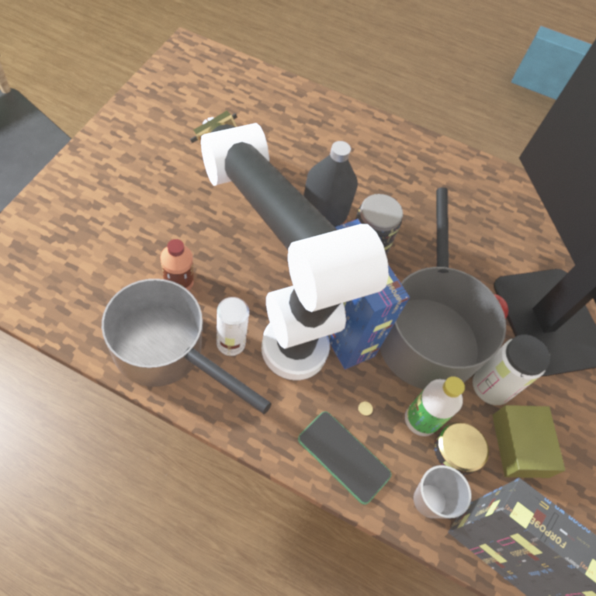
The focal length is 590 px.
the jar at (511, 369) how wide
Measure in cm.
Around 7 centimetres
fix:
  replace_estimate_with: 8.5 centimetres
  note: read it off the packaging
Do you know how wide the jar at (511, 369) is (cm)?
8.5 centimetres
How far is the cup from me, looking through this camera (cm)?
Around 120.1 centimetres
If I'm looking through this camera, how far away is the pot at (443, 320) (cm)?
Around 140 centimetres
